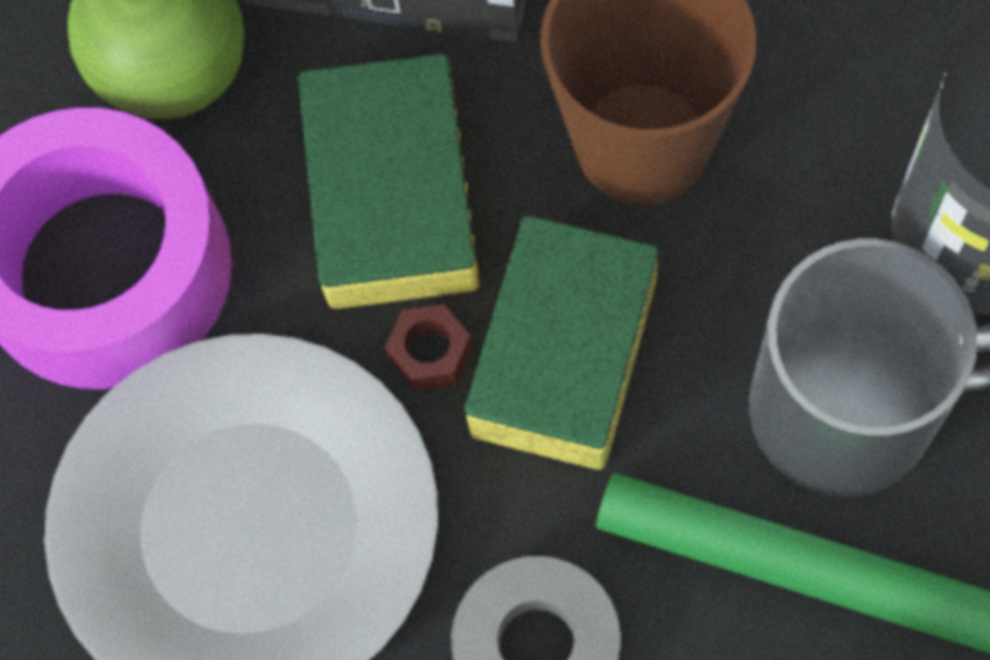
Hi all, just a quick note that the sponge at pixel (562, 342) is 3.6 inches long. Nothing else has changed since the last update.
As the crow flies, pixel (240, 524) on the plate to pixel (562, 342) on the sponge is 5.8 inches.
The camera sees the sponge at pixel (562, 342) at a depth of 27.1 inches.
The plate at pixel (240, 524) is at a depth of 27.4 inches.
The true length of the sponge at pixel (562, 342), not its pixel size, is 3.6 inches.
